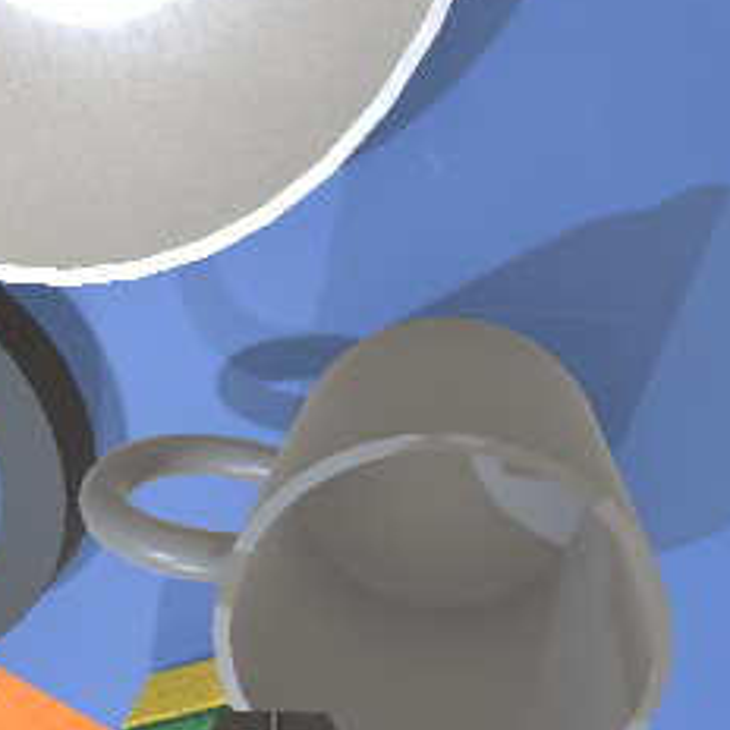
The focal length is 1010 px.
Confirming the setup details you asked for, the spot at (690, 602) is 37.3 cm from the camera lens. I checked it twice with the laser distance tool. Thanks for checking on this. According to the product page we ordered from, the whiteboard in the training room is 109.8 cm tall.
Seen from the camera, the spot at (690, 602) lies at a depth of 37.3 cm.
